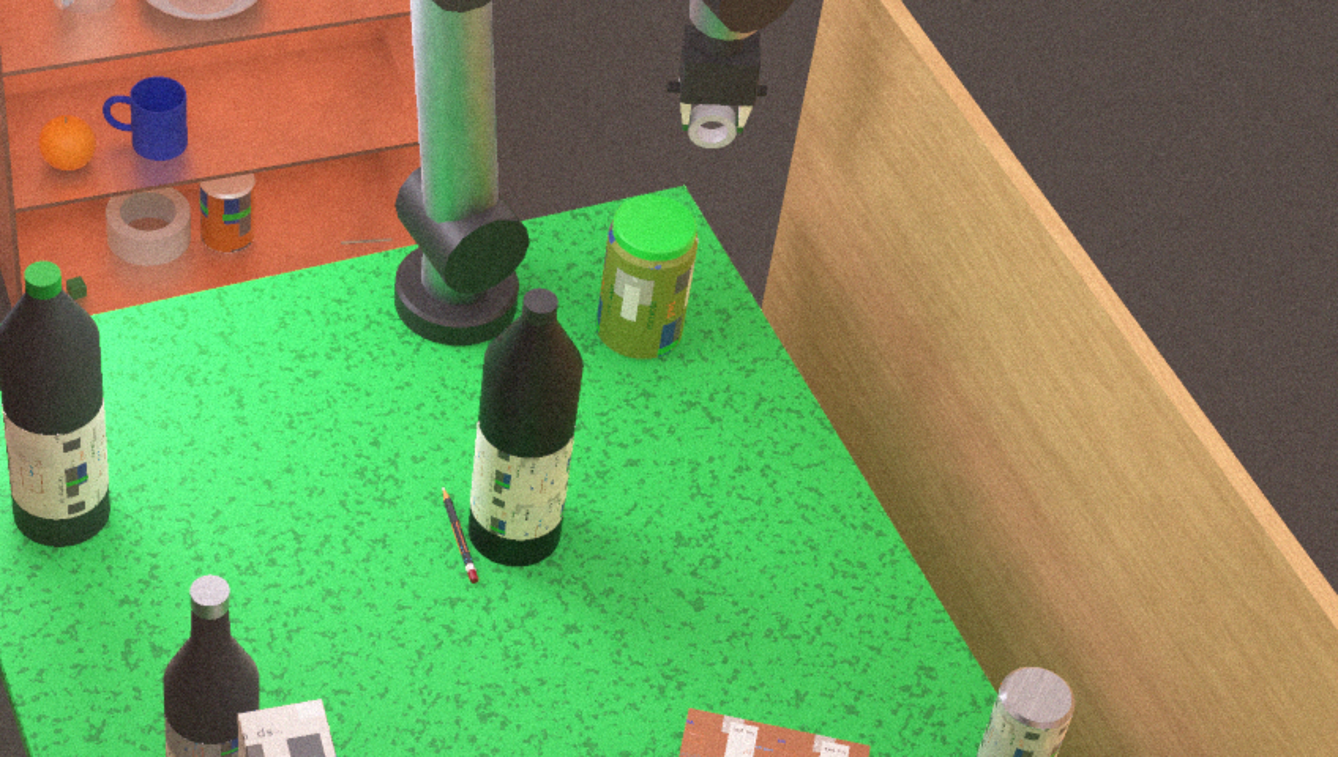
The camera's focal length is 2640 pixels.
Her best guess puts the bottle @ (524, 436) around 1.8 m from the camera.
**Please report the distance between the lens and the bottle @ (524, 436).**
2.3 m

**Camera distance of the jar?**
2.6 m

